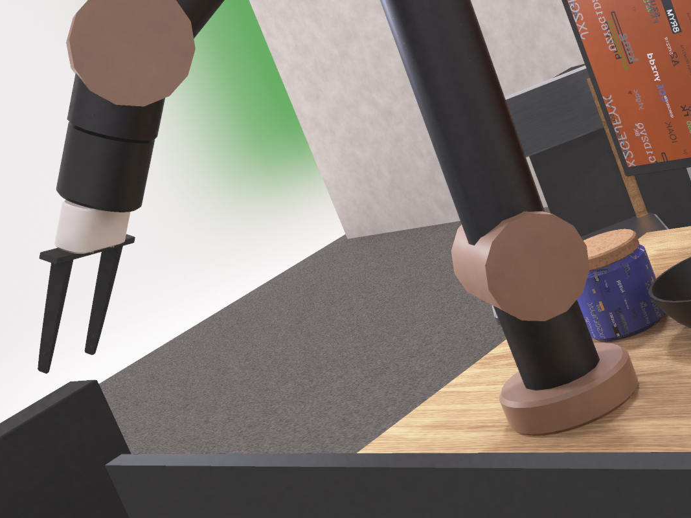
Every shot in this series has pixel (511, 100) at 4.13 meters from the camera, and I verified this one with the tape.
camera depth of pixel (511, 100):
4.13 meters
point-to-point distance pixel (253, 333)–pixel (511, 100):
3.33 meters
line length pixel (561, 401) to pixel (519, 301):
0.12 meters
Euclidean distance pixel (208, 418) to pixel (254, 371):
0.48 meters
